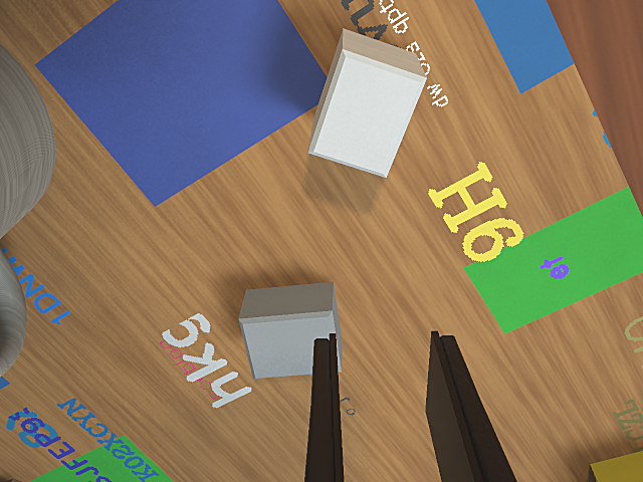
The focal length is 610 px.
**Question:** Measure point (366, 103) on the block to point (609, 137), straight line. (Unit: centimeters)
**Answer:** 9.4cm

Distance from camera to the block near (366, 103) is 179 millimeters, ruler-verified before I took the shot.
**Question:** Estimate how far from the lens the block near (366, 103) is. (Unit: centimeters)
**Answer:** 17.9cm

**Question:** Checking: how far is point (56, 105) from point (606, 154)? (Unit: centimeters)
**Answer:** 20.1cm

